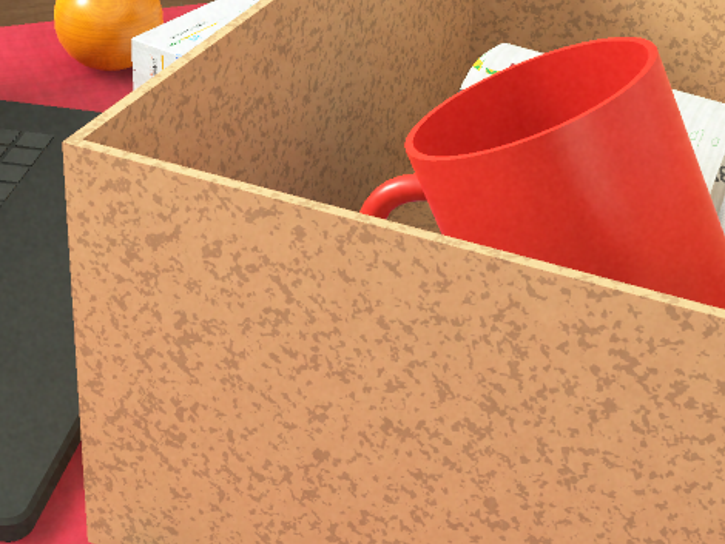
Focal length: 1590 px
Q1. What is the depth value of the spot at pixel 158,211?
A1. 20.1 inches

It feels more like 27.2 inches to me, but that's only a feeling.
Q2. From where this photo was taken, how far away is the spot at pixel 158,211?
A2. 20.1 inches

